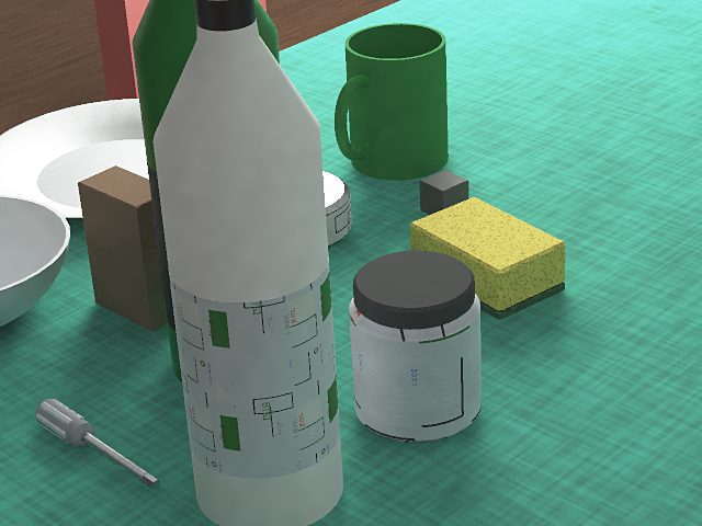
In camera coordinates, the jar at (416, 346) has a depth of 94 cm.
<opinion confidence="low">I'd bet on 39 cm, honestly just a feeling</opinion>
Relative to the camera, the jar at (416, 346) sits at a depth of 94 cm.
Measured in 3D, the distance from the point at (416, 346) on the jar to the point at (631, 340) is 20 cm.
